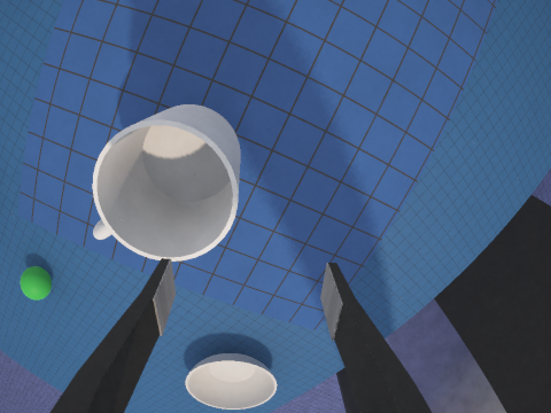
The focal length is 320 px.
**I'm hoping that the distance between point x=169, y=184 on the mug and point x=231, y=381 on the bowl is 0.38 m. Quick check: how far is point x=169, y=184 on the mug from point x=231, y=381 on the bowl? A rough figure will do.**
0.29 m

